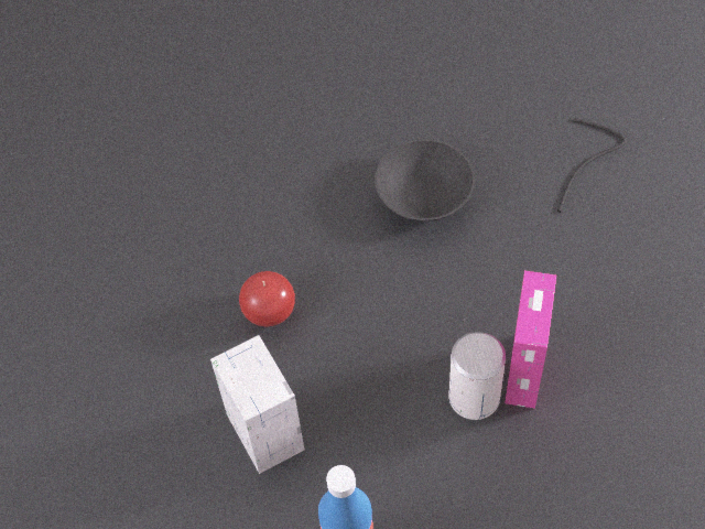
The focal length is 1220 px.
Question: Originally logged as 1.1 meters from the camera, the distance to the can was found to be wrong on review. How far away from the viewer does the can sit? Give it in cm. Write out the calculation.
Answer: Actual span ≈ 6.3 cm
Edges: (451, 374), (502, 377)
Span in the image = sqrt((502 - 451)^2 + (377 - 374)^2) = 51 px
Depth = focal length * actual span / span in the image = 1220 * 6.3 / 51 = 150.7 cm
